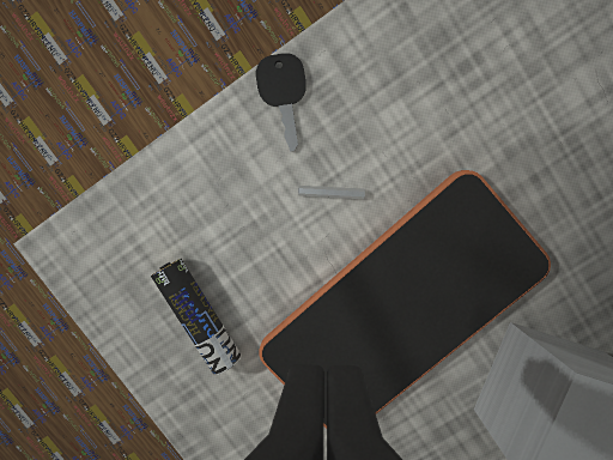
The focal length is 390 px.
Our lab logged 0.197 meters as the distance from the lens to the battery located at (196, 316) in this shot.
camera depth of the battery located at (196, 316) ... 0.197 meters
